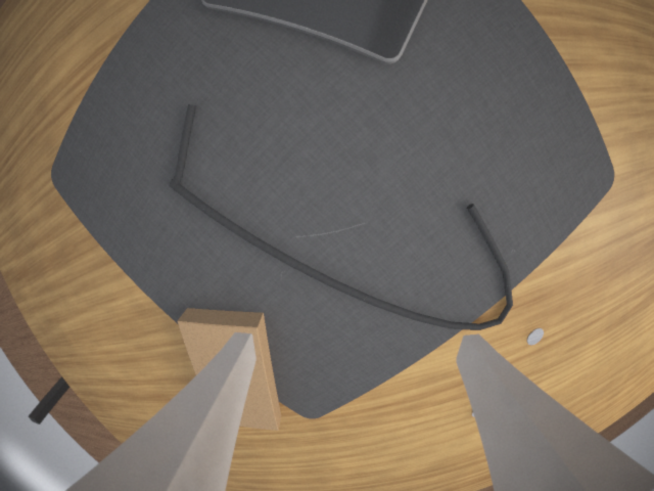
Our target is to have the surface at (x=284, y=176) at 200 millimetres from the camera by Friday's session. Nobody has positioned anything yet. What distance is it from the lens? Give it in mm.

188 millimetres

